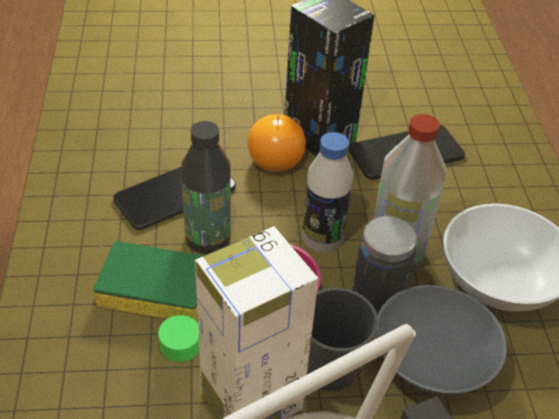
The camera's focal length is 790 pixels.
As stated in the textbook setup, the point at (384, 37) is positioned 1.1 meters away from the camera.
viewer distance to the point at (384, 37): 1.1 meters
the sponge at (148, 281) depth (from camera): 0.742 meters
